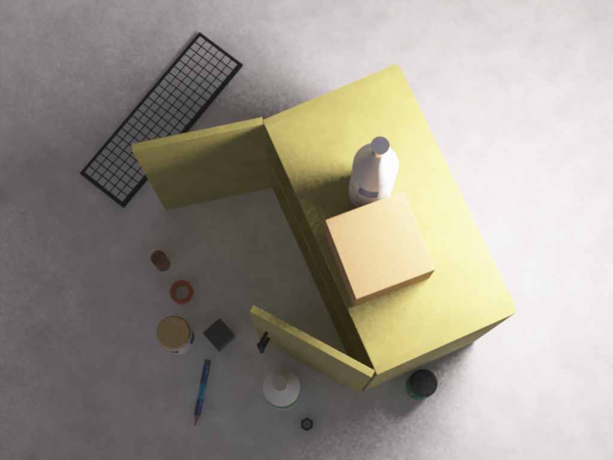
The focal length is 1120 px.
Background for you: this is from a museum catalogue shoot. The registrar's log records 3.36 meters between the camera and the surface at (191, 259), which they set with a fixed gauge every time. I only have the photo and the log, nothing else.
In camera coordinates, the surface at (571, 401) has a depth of 3.28 meters.
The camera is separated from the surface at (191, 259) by 3.36 meters.
